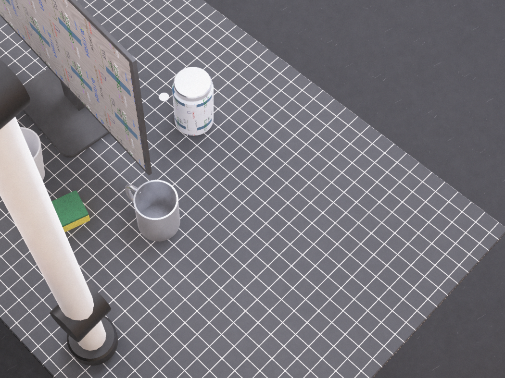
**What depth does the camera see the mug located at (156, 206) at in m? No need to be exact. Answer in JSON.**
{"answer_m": 1.6}

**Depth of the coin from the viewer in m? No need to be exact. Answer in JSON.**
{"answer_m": 1.7}

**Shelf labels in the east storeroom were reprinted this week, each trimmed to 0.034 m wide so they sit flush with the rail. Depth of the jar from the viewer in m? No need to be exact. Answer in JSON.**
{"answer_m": 1.6}

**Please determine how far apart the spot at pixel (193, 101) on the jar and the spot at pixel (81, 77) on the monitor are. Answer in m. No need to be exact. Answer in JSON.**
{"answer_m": 0.2}

